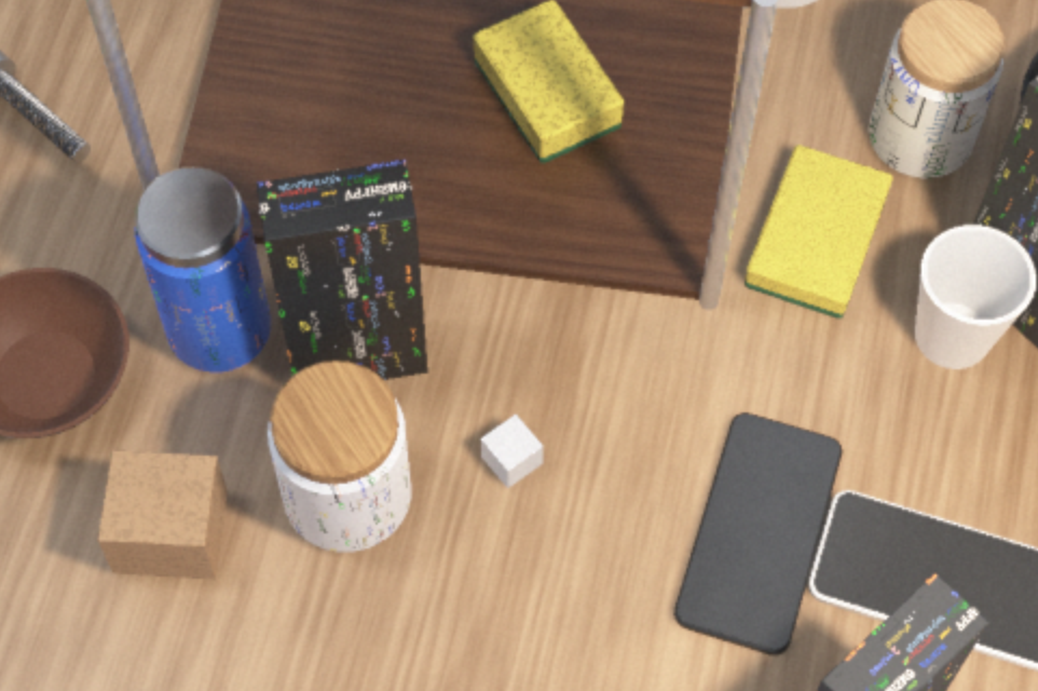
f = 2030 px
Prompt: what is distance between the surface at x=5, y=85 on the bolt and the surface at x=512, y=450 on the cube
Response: 0.44 m.

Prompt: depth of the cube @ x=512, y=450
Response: 1.23 m.

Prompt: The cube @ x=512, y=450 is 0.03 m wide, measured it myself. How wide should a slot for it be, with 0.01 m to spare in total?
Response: 0.04 m.

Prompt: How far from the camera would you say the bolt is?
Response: 1.3 m.

